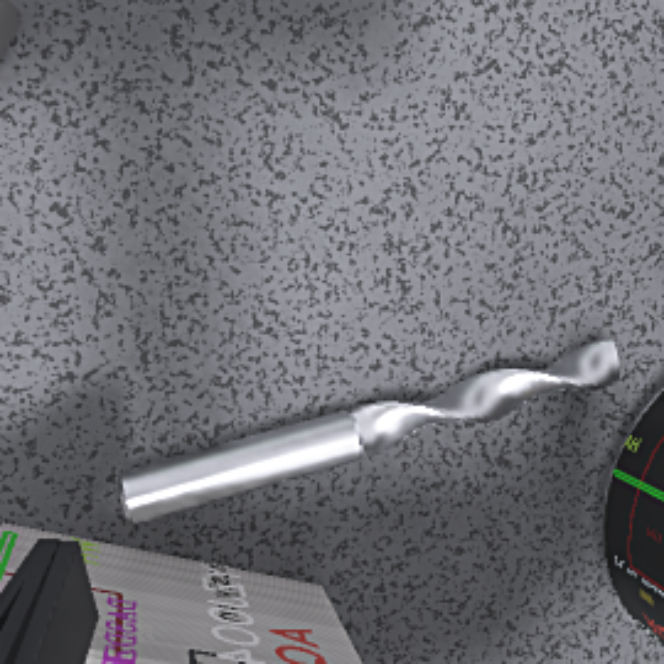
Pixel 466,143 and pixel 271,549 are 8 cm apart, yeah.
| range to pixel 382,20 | 14 cm |
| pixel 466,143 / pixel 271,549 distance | 8 cm |
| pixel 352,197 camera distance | 14 cm |
